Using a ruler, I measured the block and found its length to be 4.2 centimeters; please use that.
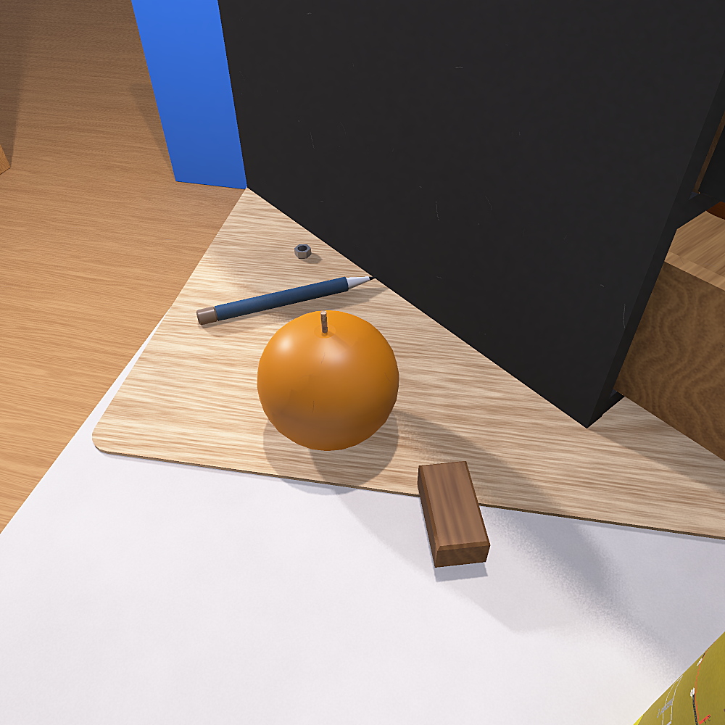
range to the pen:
35.9 centimeters
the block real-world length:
4.2 centimeters
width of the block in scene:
2.2 centimeters
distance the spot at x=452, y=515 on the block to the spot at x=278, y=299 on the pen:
17.5 centimeters
